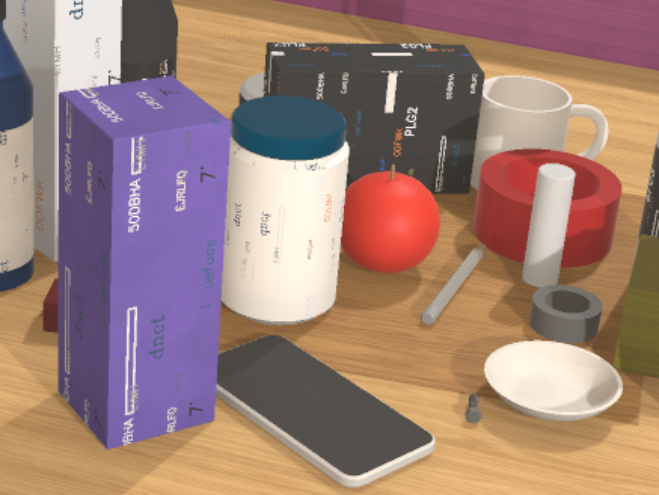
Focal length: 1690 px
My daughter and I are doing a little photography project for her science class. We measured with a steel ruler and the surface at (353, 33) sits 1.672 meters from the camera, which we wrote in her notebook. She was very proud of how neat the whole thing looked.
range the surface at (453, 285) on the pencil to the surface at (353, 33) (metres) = 0.527
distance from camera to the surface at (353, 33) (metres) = 1.672
